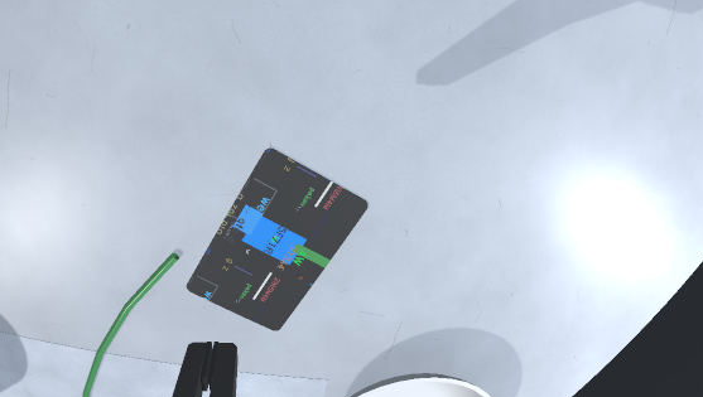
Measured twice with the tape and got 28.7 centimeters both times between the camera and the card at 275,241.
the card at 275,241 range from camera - 28.7 centimeters
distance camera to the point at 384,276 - 30.7 centimeters
